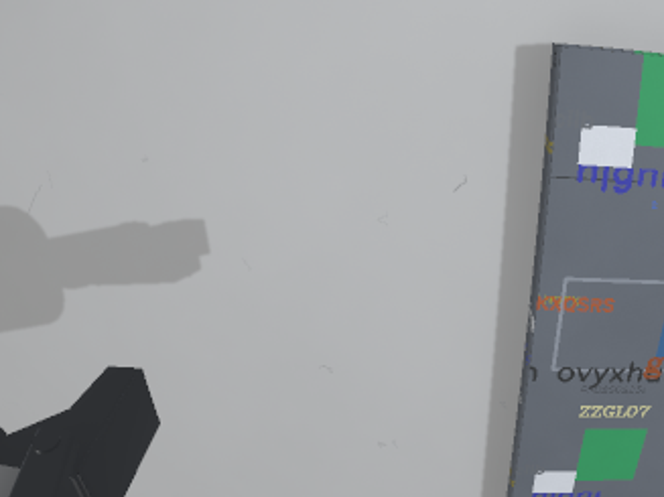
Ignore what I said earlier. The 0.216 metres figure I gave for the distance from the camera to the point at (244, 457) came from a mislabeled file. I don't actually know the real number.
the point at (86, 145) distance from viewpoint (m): 0.215
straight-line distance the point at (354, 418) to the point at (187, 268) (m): 0.089
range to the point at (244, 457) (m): 0.265
